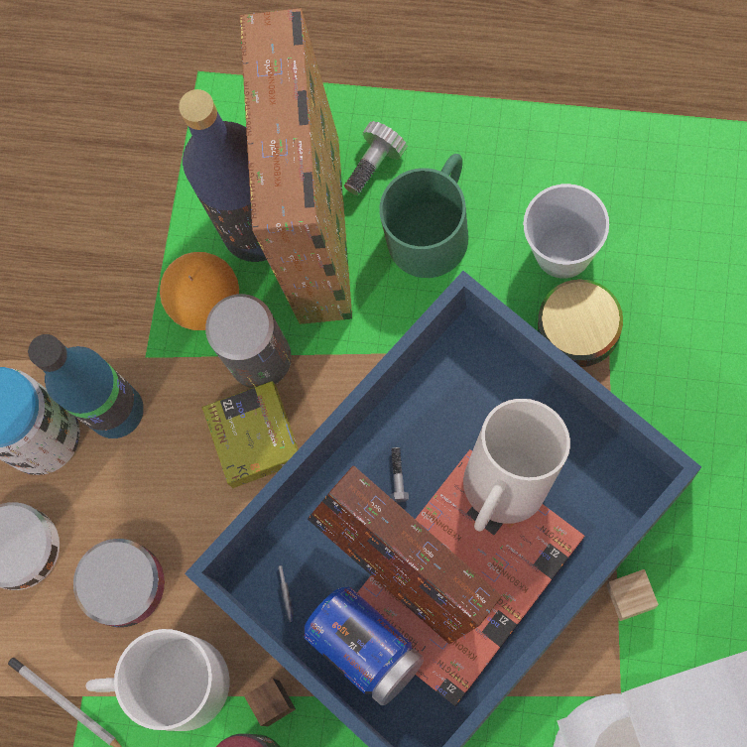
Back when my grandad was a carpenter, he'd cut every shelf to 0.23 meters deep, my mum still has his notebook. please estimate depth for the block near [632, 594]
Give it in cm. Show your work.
Physical size ≈ 3.8 cm
Edge pixels: (613, 602), (650, 588)
Size in pixels = √((650 - 613)² + (602 - 588)²) = 40 px
Focal length ≈ 1440 px
Depth = focal length · physical size / size in pixels = 1440 · 3.8 / 40 = 136.8 cm
